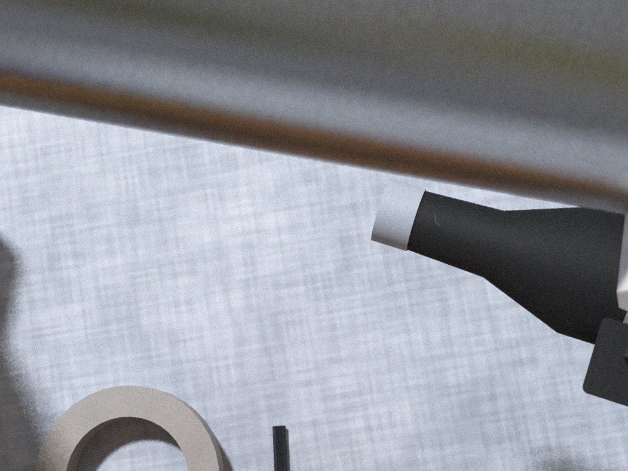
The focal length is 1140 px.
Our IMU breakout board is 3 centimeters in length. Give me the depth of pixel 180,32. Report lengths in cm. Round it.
19 centimeters

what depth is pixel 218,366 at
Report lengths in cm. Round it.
73 centimeters

